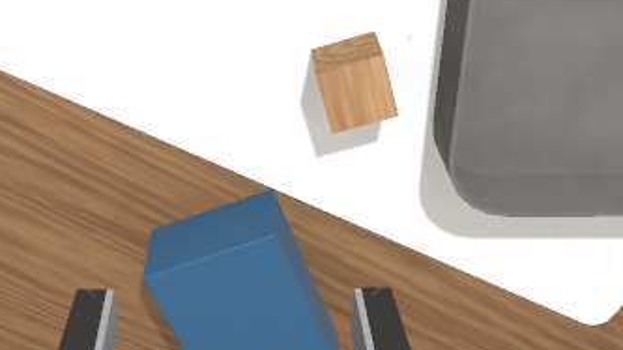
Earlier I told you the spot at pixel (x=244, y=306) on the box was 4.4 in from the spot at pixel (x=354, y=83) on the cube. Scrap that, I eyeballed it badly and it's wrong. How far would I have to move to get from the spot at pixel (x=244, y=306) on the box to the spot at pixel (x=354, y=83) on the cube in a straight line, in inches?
5.4 in
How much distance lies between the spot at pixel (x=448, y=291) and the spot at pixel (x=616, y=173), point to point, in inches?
4.7 in
